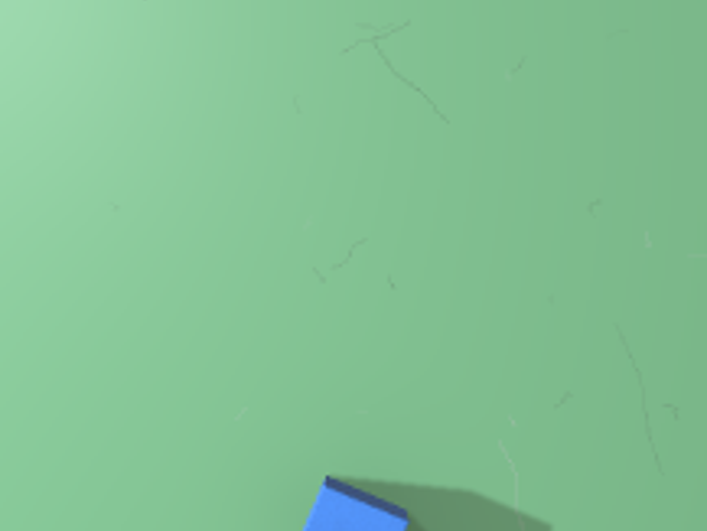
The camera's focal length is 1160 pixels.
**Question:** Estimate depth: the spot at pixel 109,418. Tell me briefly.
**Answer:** Depth: 34.8 centimeters.

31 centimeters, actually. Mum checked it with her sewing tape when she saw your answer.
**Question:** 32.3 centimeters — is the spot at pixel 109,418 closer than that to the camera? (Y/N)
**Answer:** Y

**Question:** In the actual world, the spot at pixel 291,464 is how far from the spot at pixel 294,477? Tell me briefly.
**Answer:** 0.4 centimeters

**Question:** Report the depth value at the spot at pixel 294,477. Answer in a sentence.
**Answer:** The camera is 30.9 centimeters from the spot at pixel 294,477.

